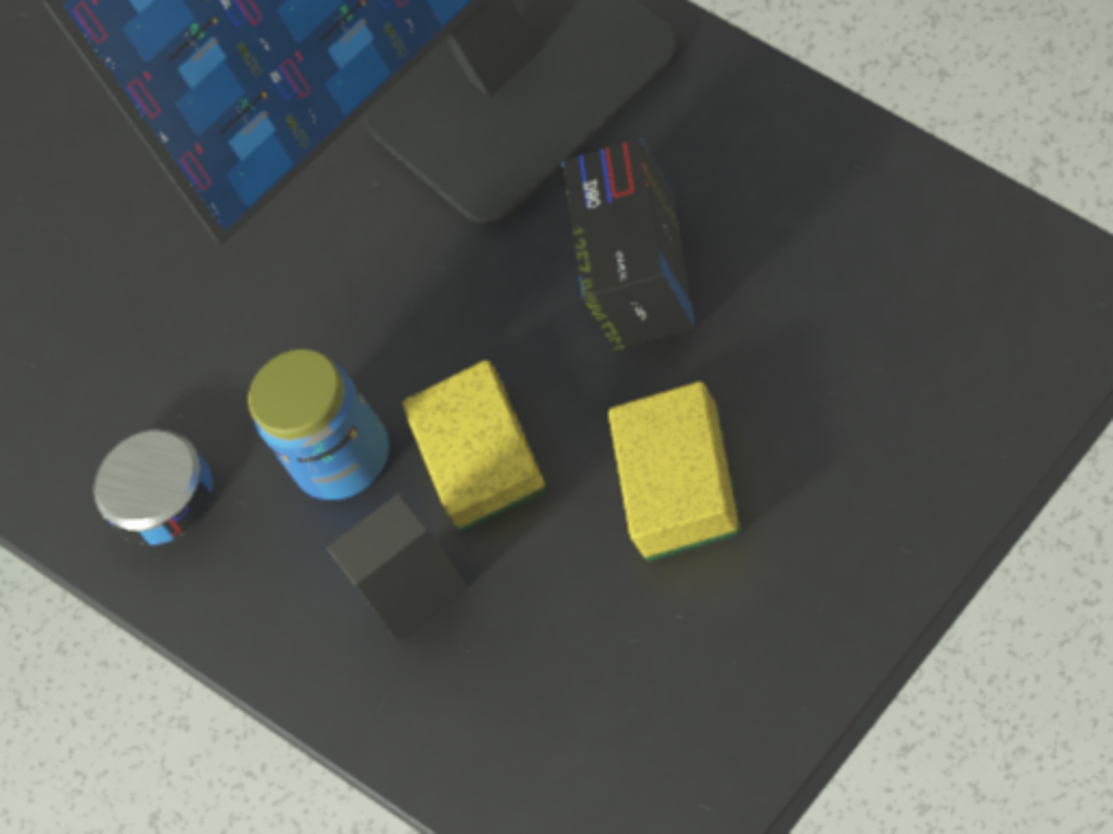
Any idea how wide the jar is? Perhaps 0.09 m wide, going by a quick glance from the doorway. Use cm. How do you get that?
Depth ≈ 377.8 cm
Endpoints: (277, 453), (359, 394)
Span in pixels = sqrt((359 - 277)^2 + (453 - 394)^2) = 101 px
Focal length ≈ 5110 px
Physical span = depth * span in pixels / focal length = 377.8 * 101 / 5110 = 7.5 cm
